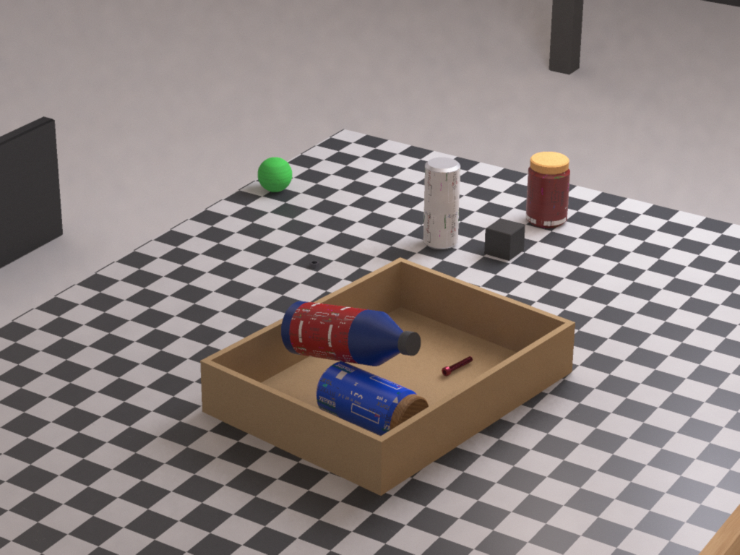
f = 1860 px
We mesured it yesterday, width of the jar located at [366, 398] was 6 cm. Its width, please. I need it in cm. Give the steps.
Real size = 6.0 cm (as stated)
There's nothing to calculate: the width is 6.0 cm.
